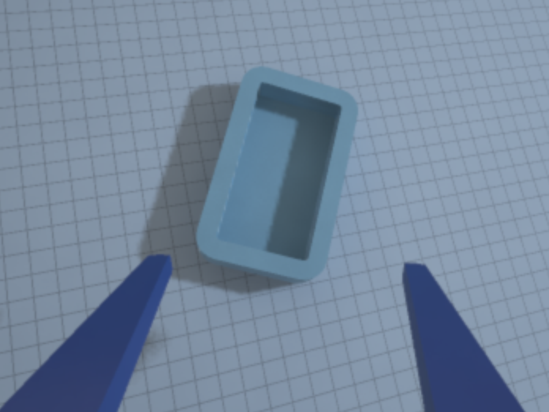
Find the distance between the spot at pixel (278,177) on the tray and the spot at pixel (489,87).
129 millimetres

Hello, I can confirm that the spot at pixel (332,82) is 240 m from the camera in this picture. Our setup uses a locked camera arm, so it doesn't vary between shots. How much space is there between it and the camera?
I think there's been a mix-up: it looks like 245 millimetres, not 240 m.

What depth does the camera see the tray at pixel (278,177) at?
226 millimetres

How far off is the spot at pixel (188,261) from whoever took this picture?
216 millimetres

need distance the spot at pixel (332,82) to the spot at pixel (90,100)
113 millimetres

